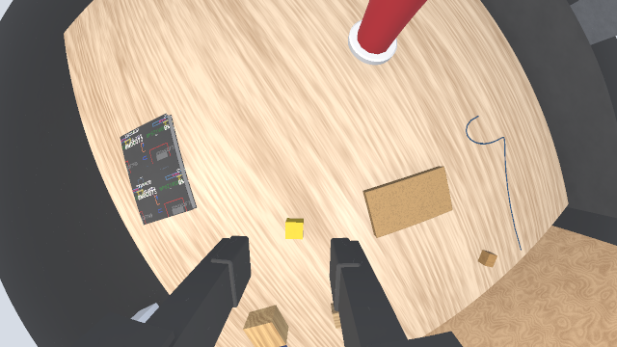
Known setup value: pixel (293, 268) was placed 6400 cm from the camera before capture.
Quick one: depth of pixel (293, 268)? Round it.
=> About 44 cm, going by the photo. Is 6400 cm a typo?
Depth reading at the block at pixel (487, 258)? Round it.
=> 41 cm
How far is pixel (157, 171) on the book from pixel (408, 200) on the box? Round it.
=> 45 cm
